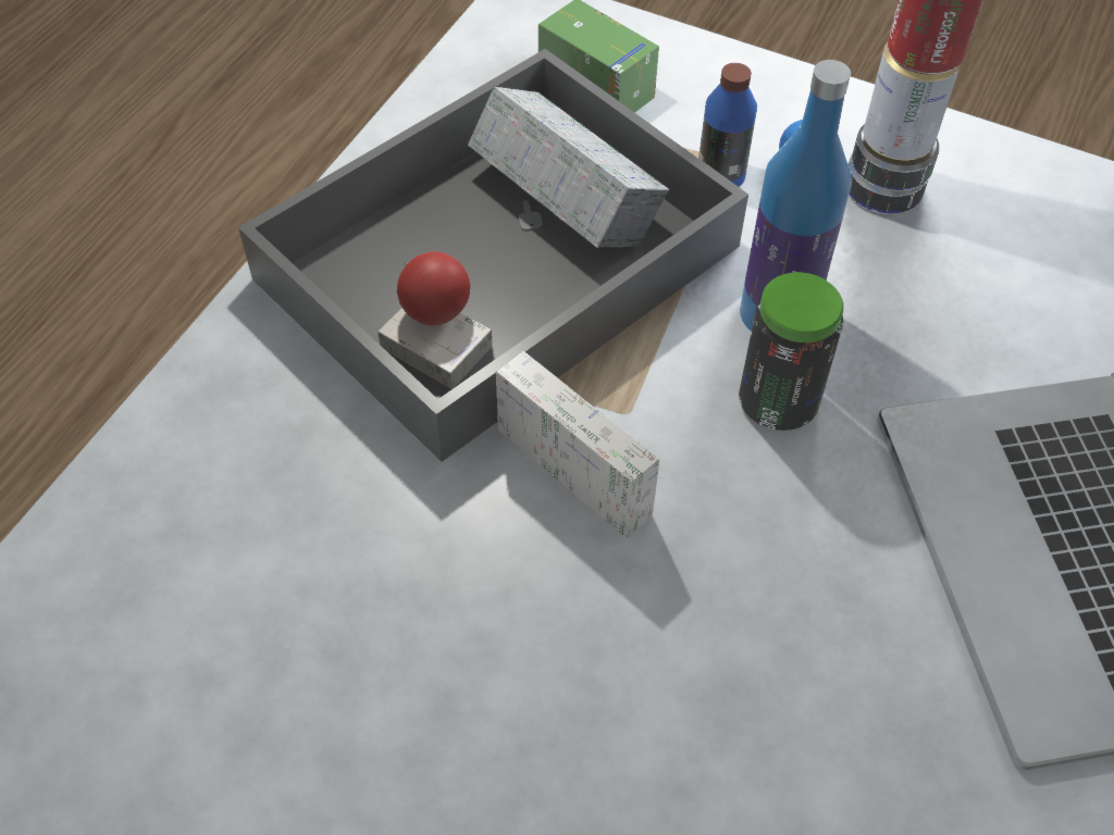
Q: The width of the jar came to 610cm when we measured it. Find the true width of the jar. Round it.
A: That 610cm doesn't fit this picture. I'd estimate 7cm.
